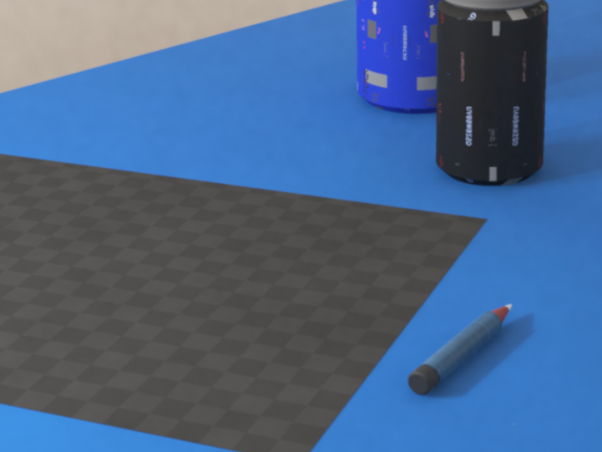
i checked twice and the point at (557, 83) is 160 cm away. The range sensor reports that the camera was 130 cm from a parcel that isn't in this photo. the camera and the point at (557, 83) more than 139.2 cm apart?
yes
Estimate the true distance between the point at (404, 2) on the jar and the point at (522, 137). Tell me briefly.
Straight-line distance, the point at (404, 2) on the jar to the point at (522, 137): 20 cm.
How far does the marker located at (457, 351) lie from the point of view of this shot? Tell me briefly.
Along the camera's viewing axis, the marker located at (457, 351) is 108.6 cm out.
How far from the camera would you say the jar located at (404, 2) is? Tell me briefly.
Relative to the camera, the jar located at (404, 2) sits at a depth of 148.6 cm.
